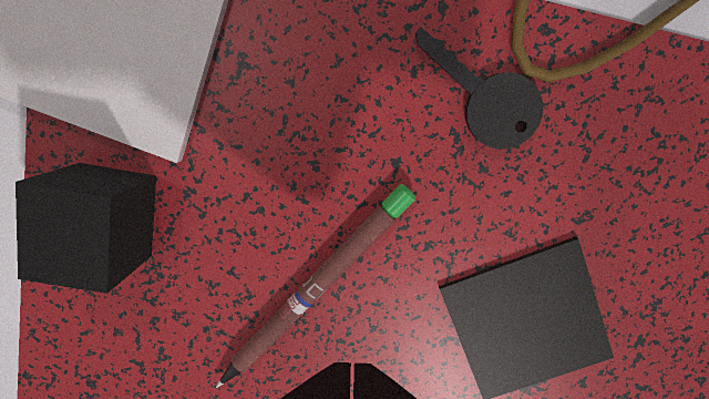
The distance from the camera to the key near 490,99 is 14.4 cm.
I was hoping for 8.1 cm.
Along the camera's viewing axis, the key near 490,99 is 14.4 cm out.
